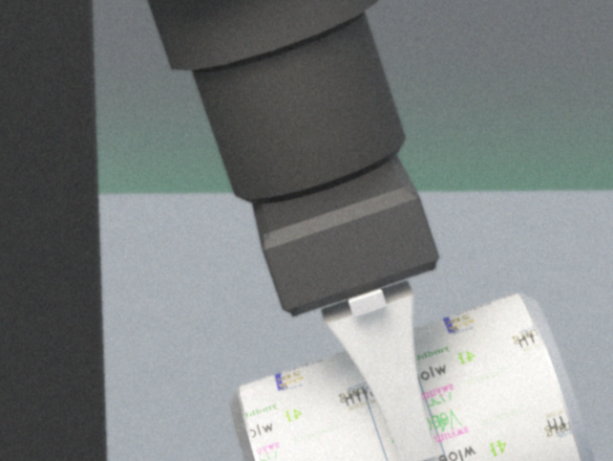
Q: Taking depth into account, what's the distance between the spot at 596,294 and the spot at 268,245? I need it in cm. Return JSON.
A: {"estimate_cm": 392.9}
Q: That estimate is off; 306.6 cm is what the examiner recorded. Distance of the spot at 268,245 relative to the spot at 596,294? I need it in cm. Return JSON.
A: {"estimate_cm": 306.6}
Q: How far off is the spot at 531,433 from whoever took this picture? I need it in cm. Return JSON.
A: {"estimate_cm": 64.8}
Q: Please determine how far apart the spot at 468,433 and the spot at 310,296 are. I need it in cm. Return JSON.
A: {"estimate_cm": 6.3}
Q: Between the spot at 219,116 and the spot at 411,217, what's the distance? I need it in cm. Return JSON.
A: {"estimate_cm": 6.2}
